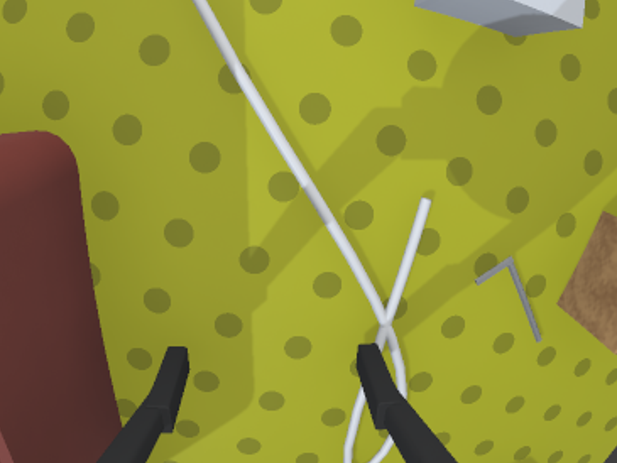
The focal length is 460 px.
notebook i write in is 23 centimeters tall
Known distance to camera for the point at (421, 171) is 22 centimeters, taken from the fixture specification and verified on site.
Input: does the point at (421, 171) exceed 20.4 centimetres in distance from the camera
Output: yes
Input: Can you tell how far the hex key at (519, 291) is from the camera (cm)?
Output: 24.3
